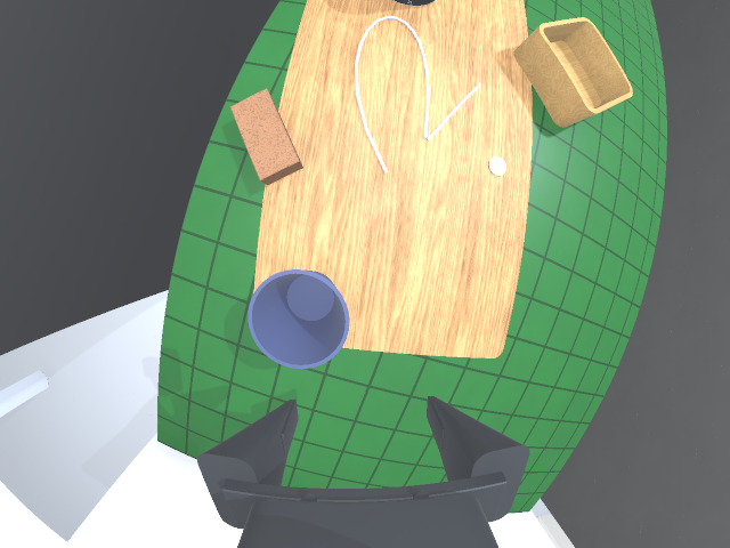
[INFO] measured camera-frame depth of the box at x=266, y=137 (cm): 24
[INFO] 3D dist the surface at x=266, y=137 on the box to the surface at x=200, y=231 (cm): 12
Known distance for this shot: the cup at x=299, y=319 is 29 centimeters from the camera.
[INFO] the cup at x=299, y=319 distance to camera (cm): 29
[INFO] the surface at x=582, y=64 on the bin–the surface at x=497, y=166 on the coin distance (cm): 23
